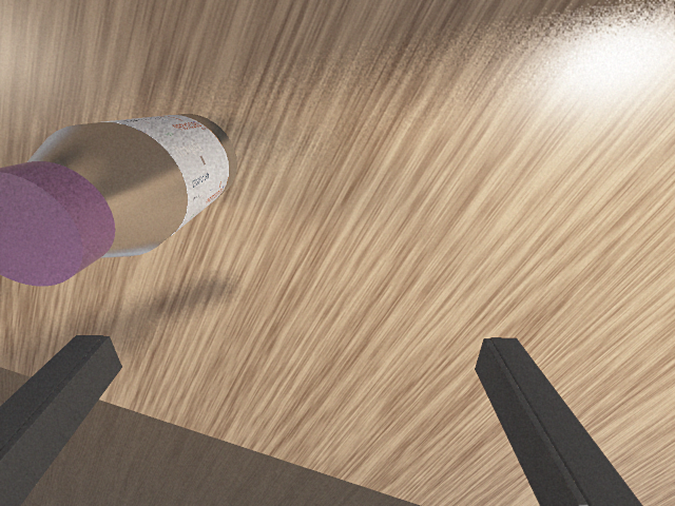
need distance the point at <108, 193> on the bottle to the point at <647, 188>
approx. 254mm
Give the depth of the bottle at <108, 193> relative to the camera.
approx. 91mm
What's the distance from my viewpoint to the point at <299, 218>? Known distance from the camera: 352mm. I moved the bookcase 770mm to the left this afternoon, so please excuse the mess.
352mm
